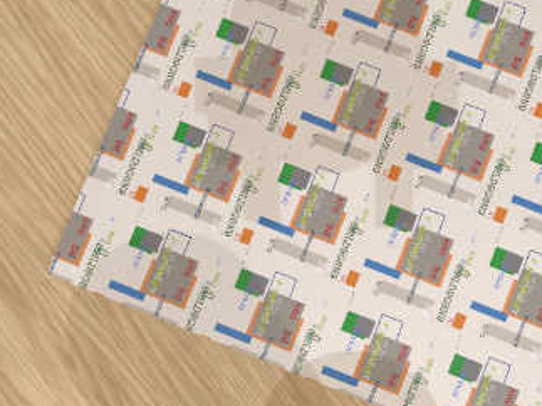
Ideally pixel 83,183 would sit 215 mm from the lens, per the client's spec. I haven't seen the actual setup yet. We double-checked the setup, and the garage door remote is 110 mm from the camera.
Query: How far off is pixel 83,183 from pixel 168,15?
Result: 88 mm
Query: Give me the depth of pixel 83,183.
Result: 314 mm
